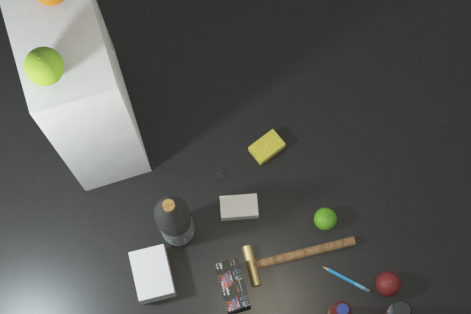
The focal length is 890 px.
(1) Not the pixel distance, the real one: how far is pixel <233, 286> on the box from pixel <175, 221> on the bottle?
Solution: 0.26 m.
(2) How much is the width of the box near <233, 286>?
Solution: 0.06 m.
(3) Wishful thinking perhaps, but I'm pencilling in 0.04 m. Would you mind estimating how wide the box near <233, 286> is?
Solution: 0.06 m.
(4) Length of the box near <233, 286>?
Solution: 0.14 m.
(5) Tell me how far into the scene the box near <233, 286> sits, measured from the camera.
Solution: 2.3 m.
